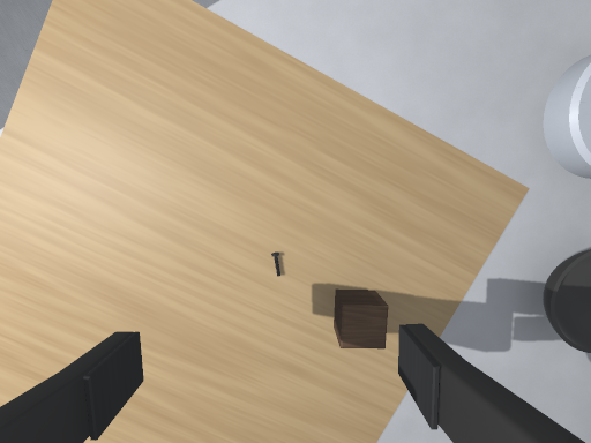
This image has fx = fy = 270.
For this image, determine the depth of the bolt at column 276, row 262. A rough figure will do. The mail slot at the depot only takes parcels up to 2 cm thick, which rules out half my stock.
Estimated at 20 cm.
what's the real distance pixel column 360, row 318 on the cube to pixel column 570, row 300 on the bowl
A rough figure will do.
My estimate is 17 cm.
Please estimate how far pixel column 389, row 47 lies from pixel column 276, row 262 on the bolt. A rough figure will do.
It comes to 17 cm.
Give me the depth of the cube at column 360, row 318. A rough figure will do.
That's 18 cm.
